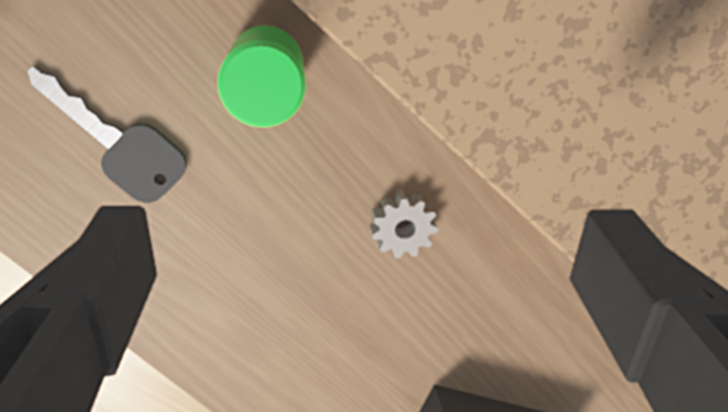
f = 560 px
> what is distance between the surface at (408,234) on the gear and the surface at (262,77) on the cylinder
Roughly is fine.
around 8 centimeters
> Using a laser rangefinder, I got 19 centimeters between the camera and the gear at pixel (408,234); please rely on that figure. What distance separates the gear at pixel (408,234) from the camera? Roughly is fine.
19 centimeters
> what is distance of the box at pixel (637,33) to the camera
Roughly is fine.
around 11 centimeters
